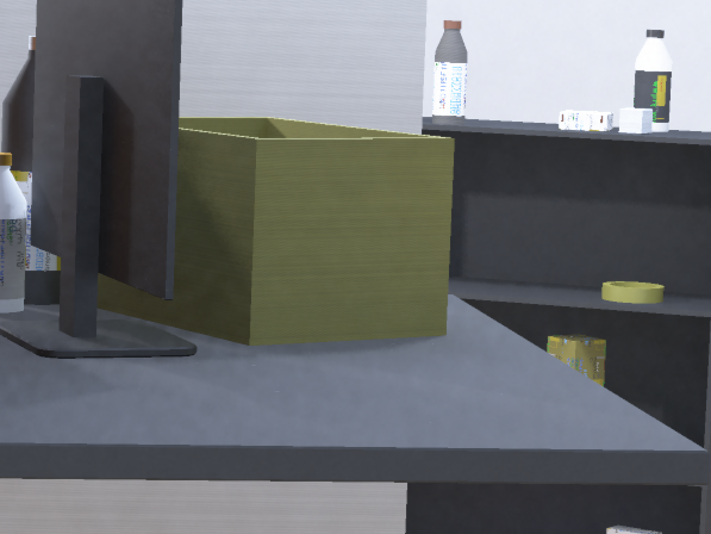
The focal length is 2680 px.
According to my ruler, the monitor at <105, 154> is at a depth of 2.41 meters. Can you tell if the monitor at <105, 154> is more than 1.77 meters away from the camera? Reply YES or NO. YES.
